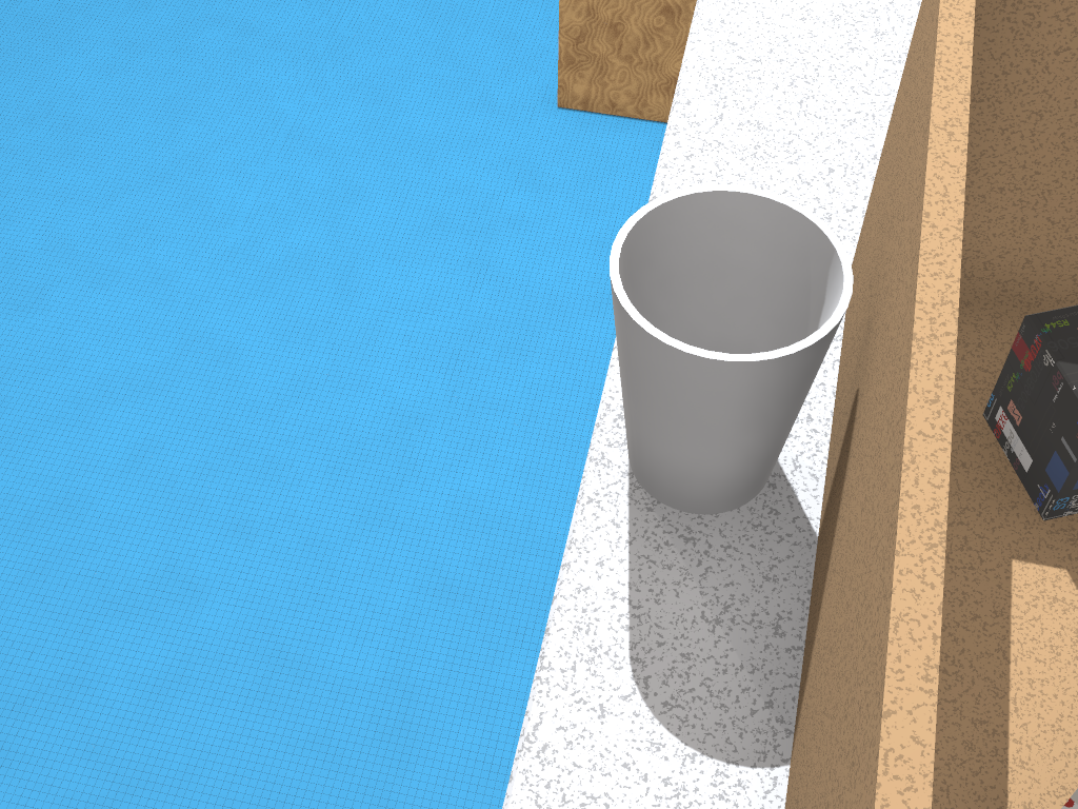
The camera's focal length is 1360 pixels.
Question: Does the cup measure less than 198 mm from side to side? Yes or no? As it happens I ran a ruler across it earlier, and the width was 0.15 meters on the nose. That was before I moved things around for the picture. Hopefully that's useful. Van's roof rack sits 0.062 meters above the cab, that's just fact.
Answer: Yes.

